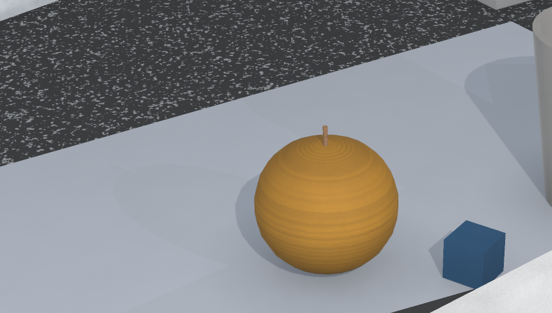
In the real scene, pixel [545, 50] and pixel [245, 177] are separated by 19.1 centimetres, point to point.
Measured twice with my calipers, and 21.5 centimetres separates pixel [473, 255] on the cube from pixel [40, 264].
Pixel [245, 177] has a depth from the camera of 76.1 centimetres.
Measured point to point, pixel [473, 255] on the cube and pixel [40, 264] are 21.5 centimetres apart.
